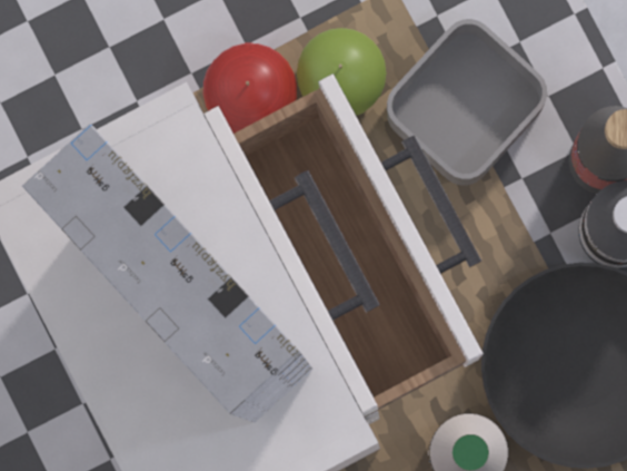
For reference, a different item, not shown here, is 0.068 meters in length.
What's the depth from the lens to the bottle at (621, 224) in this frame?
That's 2.25 meters.
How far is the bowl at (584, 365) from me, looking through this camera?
Maybe 2.4 meters.
